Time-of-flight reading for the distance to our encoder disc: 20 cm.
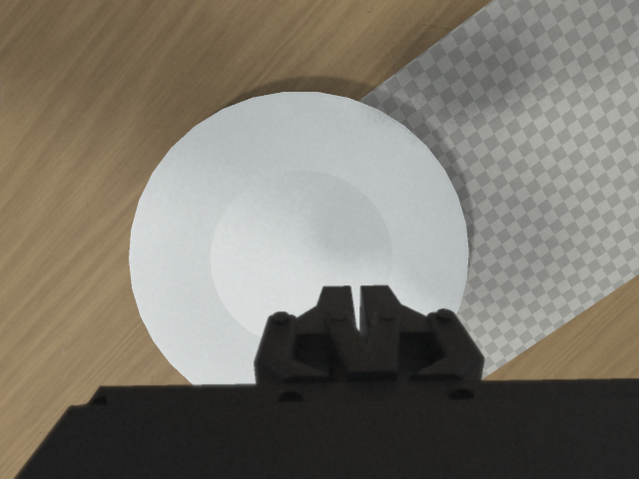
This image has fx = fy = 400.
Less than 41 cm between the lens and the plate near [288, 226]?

Yes.

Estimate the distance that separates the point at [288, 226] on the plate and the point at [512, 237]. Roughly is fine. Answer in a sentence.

A straight line from the point at [288, 226] on the plate to the point at [512, 237] would be 16 cm long.

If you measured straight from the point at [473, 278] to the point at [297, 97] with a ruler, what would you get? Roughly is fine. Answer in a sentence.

Measured point to point, the point at [473, 278] and the point at [297, 97] are 18 cm apart.

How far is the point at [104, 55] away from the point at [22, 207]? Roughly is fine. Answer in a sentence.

The straight-line distance between the point at [104, 55] and the point at [22, 207] is 11 cm.

